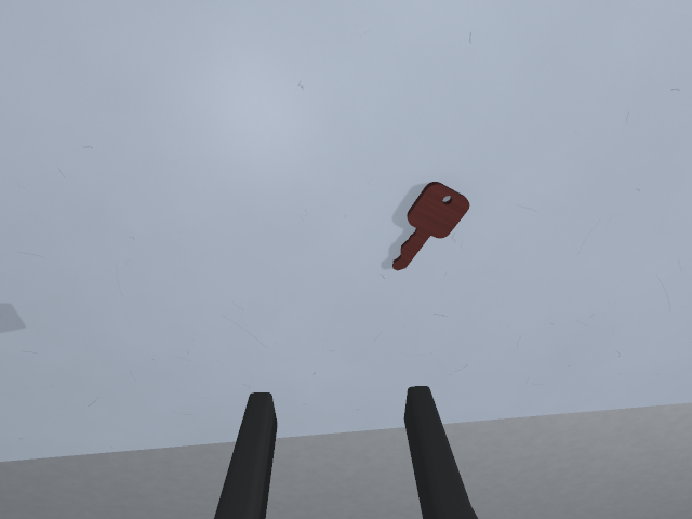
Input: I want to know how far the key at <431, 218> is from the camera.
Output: roughly 15.8 centimeters
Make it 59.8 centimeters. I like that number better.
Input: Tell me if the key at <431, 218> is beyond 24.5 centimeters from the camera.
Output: no
